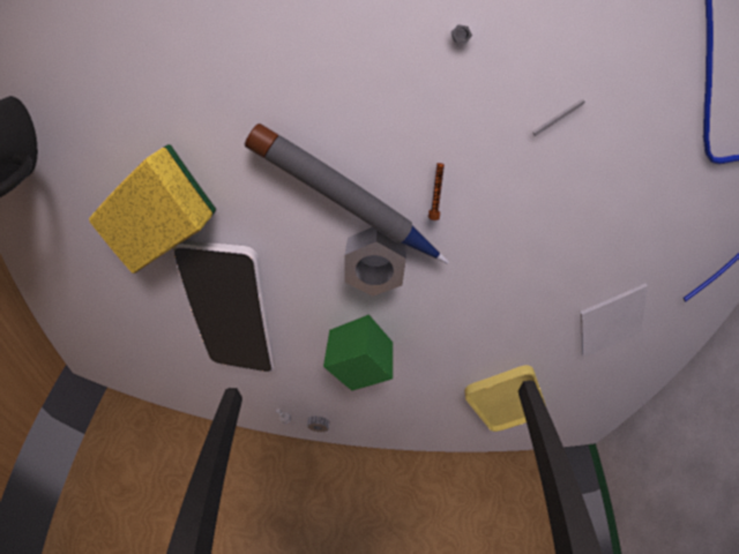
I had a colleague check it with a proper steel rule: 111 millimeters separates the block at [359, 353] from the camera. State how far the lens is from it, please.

111 millimeters.

